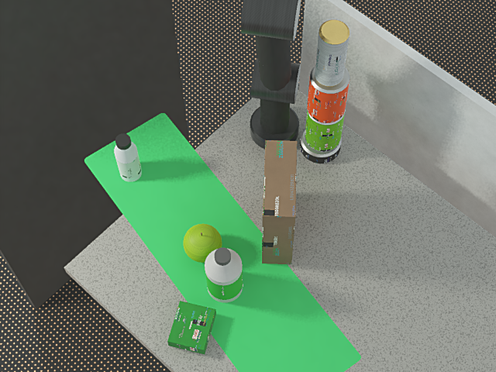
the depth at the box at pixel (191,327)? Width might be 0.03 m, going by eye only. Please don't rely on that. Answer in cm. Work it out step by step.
Actual size ~ 7.1 cm
Opposite edges: (173, 322), (210, 332)
Size in the image = sqrt((210 - 173)**2 + (332 - 322)**2) = 38 px
Focal length ~ 900 px
Distance = focal length * actual size / size in the image = 900 * 7.1 / 38 = 168.2 cm
